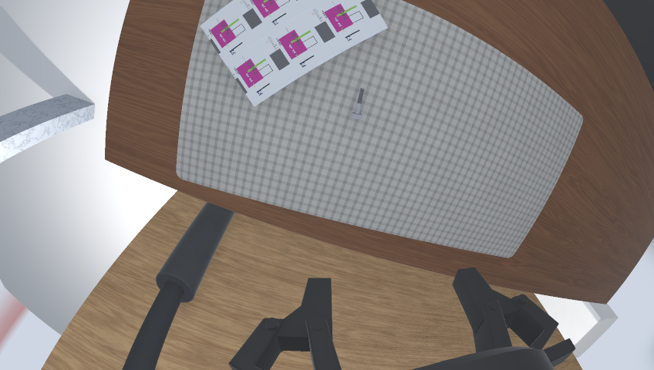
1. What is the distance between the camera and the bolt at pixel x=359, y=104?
329 mm
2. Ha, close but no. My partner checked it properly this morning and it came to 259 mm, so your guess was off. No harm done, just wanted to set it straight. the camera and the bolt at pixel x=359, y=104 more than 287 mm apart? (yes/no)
No
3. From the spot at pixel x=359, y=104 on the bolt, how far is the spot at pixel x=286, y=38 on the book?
96 mm
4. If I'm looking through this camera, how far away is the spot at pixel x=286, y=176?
300 mm
